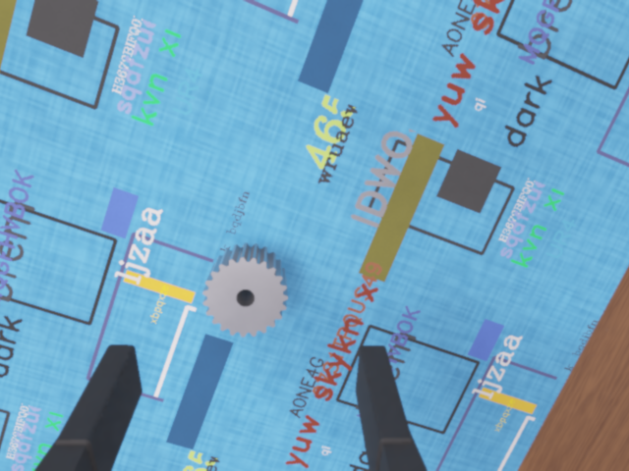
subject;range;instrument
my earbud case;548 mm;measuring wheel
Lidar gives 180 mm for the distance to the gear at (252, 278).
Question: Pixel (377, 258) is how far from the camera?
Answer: Depth: 209 mm.

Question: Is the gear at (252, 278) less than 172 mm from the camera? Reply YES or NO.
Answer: NO

